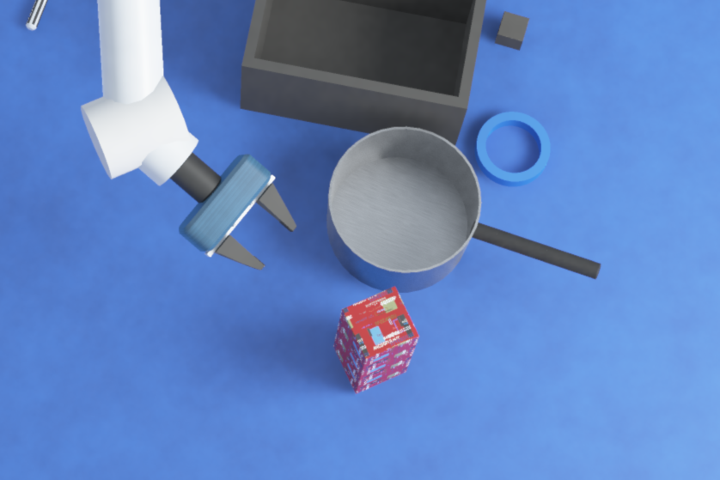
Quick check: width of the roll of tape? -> approx. 0.1 metres
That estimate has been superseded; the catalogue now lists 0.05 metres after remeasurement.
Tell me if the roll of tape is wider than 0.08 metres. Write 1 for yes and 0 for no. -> 0
